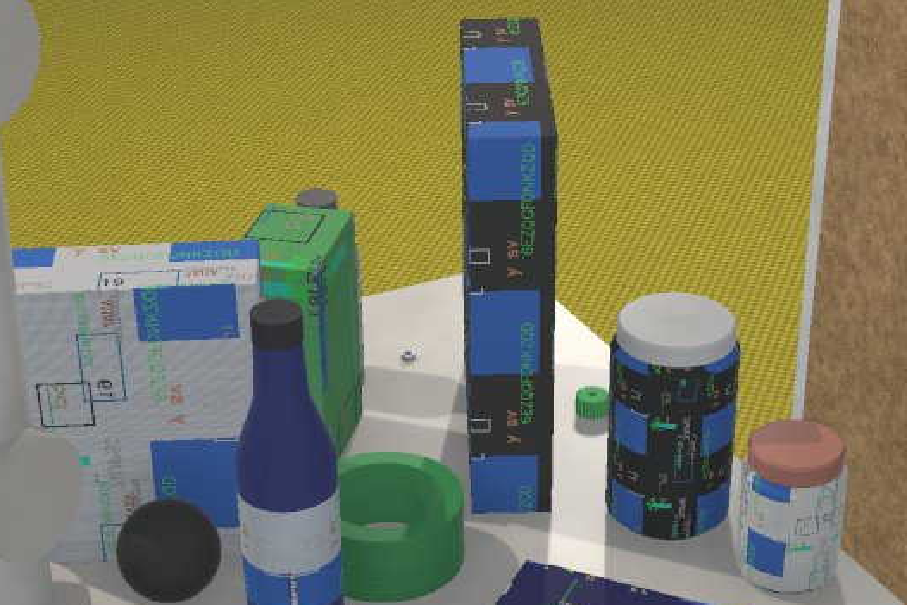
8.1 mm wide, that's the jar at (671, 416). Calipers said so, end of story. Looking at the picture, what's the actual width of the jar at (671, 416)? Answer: About 8.1cm, going by the photo. Is 8.1 mm a typo?
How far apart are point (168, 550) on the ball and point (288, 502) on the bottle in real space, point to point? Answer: approximately 11.9cm
